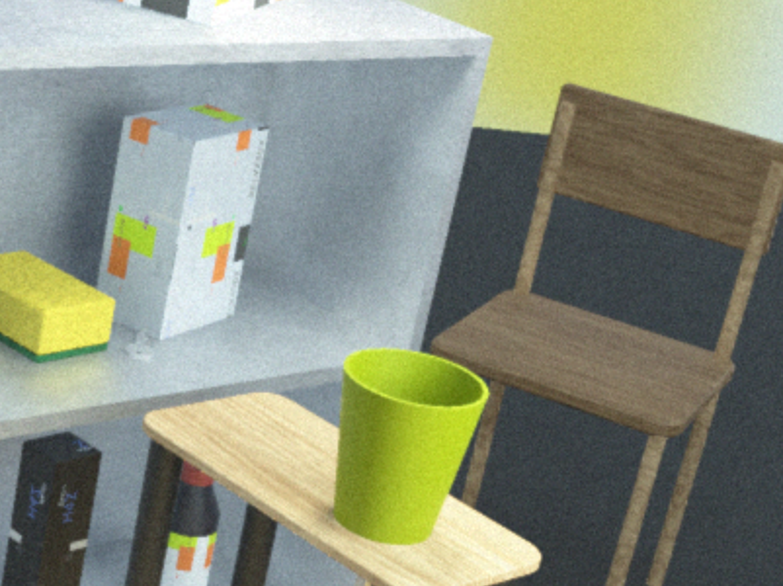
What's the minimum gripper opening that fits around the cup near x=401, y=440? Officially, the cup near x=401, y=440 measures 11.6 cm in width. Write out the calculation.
True span = 11.6 cm, as given
There's nothing to calculate: the width is 11.6 cm.
